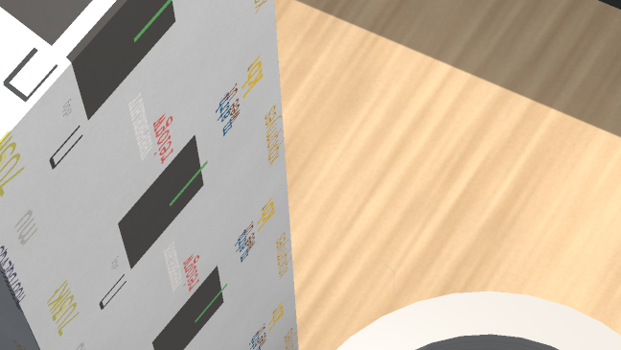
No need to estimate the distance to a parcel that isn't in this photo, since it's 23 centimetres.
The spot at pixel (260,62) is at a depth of 38.3 centimetres.
